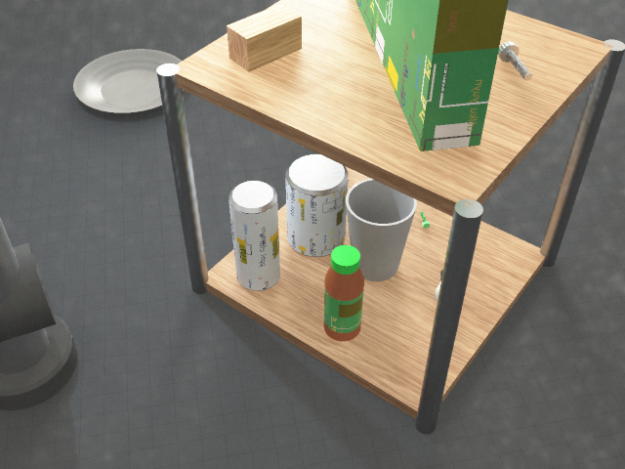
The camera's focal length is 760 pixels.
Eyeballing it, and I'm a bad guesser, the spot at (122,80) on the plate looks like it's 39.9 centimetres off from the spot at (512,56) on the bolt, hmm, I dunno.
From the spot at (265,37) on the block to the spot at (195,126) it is 48.3 centimetres.
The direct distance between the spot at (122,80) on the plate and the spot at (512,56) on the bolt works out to 73.7 centimetres.
